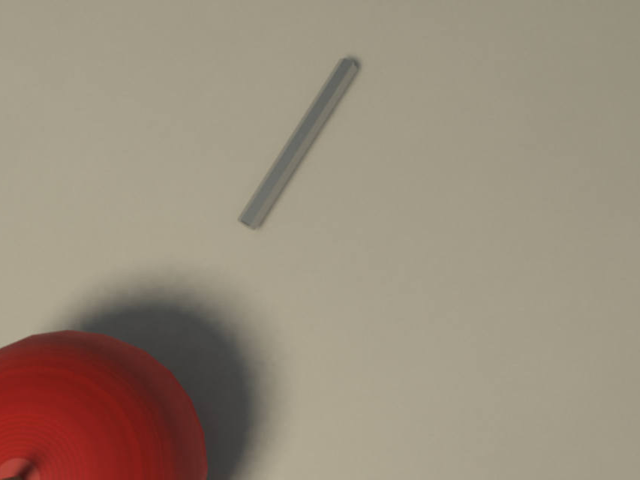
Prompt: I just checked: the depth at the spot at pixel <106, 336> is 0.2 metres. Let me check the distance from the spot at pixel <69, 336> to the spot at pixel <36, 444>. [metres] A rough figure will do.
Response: Around 0.03 metres.

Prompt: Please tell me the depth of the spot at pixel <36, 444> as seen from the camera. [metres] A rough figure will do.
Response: Around 0.17 metres.

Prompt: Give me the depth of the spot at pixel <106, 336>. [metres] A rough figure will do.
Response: 0.2 metres.

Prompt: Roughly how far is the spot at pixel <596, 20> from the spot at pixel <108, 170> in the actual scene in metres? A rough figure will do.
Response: Around 0.16 metres.

